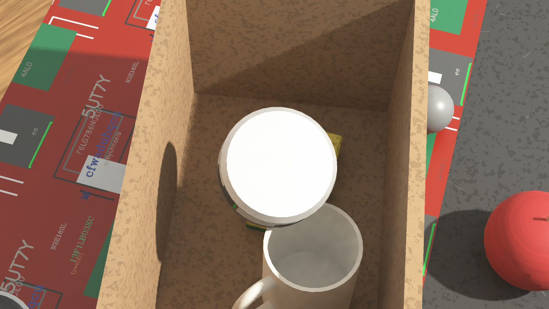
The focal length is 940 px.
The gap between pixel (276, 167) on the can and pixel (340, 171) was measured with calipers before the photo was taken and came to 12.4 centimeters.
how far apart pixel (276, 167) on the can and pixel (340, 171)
12.4 centimeters.
